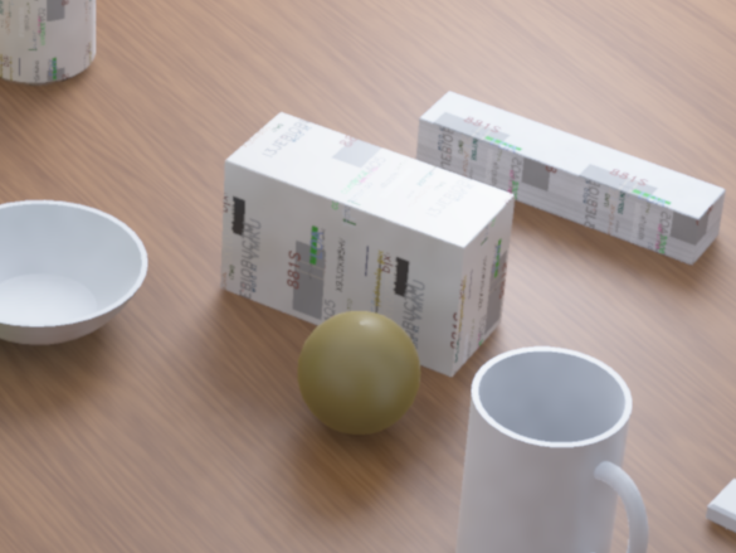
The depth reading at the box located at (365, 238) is 5.2 ft.
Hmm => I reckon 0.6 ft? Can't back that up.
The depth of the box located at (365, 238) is 5.2 ft.
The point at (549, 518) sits 4.7 ft from the camera.
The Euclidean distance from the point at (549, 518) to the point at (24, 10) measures 1.9 ft.
